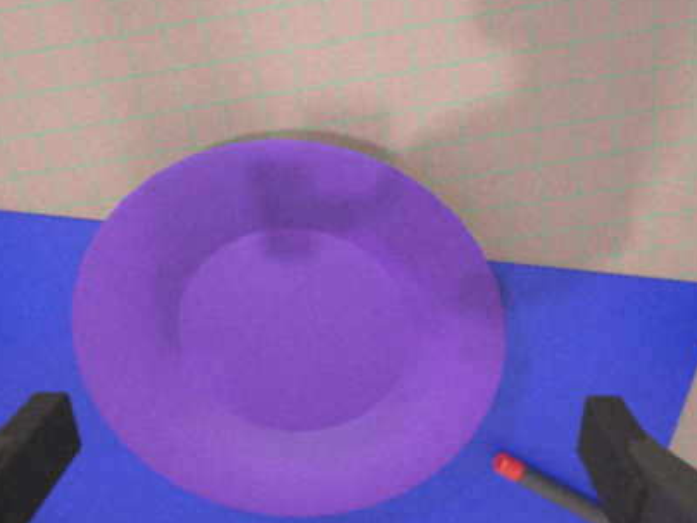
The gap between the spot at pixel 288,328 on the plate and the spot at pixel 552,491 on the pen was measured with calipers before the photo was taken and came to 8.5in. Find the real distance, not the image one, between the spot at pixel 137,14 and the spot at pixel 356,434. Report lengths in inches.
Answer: 11.2in.
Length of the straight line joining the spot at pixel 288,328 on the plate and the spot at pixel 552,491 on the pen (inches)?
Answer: 8.5in.
